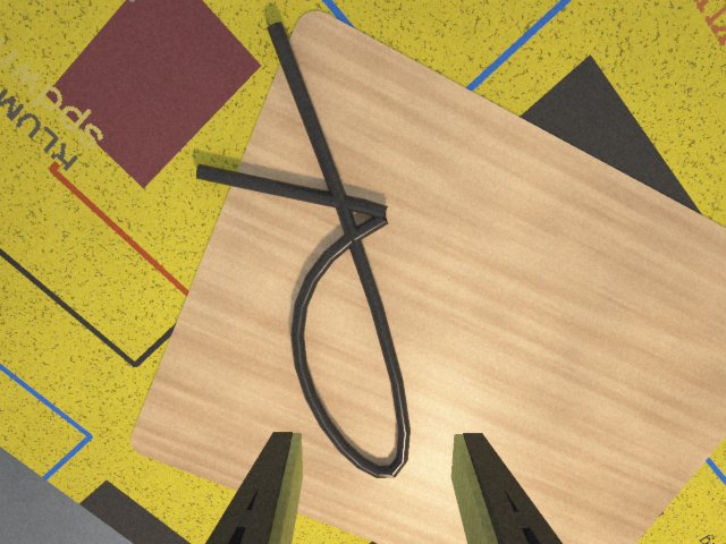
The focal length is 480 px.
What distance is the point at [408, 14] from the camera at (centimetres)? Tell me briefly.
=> Close to 18.8 cm.
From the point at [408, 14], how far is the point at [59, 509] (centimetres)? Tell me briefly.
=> About 160.4 cm apart.
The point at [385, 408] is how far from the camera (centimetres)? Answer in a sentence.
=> I'd estimate 24.1 cm.
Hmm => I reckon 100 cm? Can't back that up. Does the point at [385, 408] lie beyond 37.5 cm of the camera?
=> no
